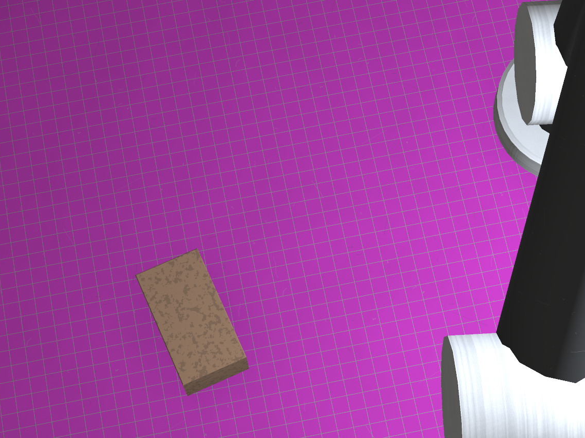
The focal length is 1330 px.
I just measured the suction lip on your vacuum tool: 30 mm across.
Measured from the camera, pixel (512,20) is 1230 mm away.
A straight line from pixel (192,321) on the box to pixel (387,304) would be 171 mm long.
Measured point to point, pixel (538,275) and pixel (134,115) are 549 mm apart.
